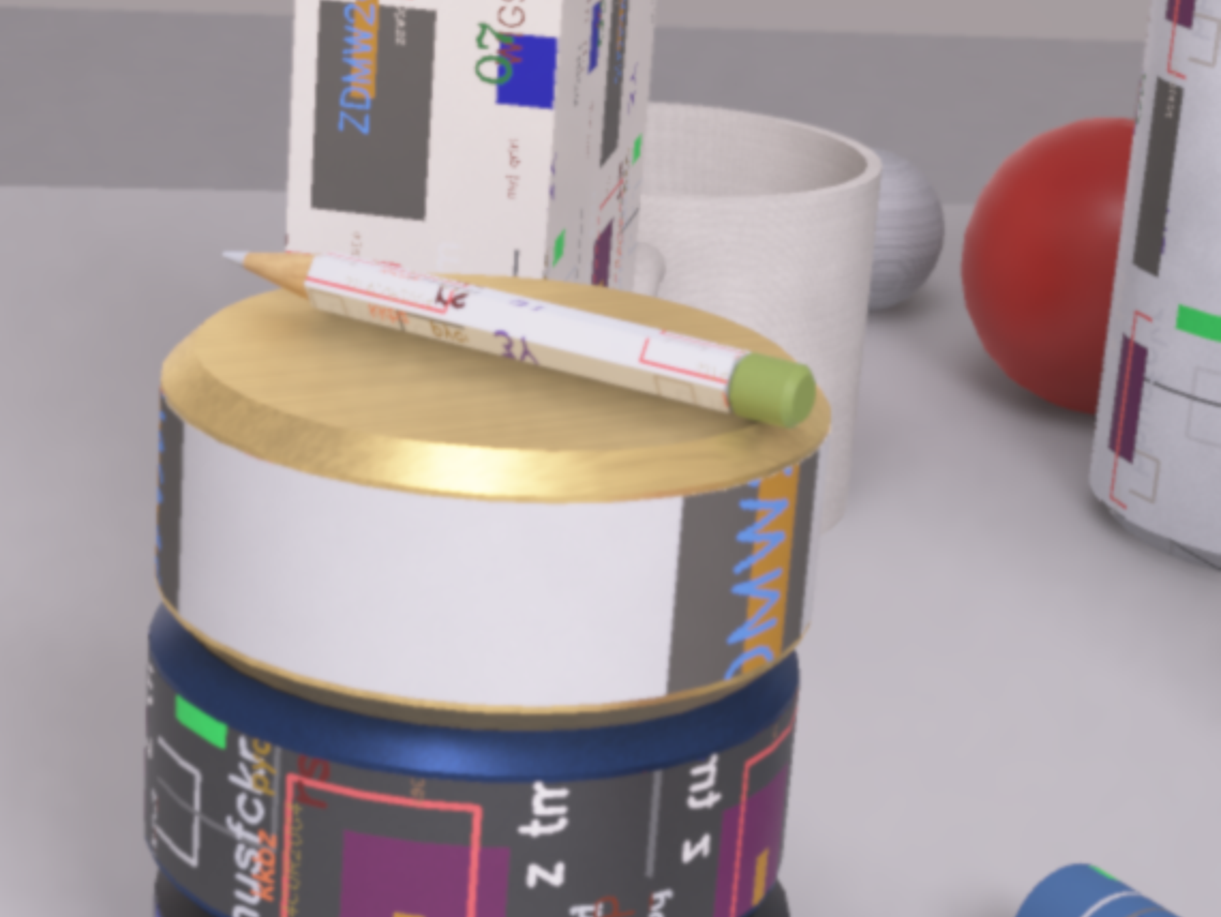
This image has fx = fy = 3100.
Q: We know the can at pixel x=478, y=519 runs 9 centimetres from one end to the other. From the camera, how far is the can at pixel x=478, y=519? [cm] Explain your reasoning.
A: Real size ≈ 9.0 cm (as stated)
Edges: (159, 472), (813, 588)
Size in the image = √((813 − 159)² + (588 − 472)²) = 664 px
Distance = focal length × real size ÷ size in the image = 3100 × 9.0 ÷ 664 = 42.0 cm
